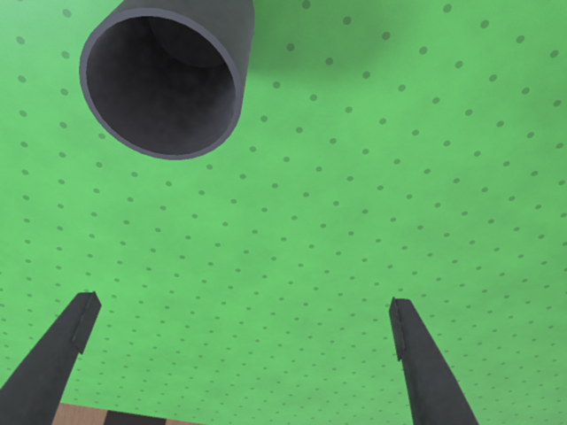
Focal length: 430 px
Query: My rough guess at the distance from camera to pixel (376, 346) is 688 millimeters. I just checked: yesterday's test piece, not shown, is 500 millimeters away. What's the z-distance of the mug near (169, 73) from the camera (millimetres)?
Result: ~272 millimeters
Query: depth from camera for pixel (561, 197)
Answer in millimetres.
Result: ~376 millimeters
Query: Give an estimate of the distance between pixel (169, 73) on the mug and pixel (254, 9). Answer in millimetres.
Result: ~68 millimeters
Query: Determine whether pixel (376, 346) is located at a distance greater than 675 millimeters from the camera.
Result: No
